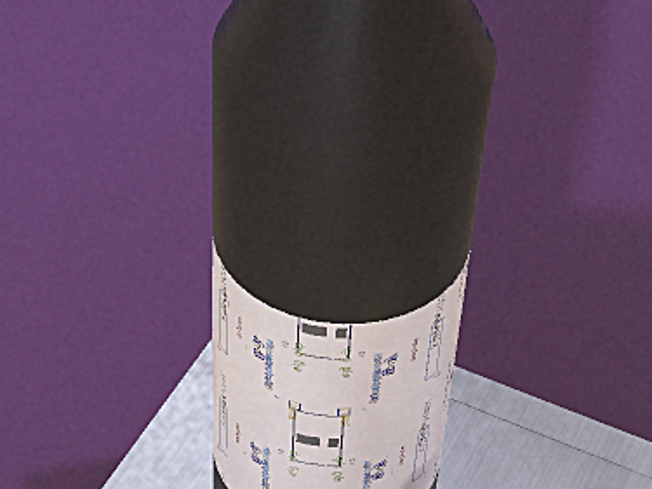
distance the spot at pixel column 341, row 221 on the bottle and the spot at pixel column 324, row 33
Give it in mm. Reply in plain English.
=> 62 millimeters or so.
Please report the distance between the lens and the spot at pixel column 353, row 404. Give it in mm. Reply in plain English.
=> 604 millimeters from the camera.
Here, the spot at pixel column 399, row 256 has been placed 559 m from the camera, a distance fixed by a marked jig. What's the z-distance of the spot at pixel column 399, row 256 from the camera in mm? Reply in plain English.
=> About 559 millimeters, going by the photo. Is 559 m a typo?
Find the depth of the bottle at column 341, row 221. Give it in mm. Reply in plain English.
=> 544 millimeters or so.
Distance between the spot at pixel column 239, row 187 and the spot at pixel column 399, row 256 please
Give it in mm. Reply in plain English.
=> Roughly 55 millimeters.
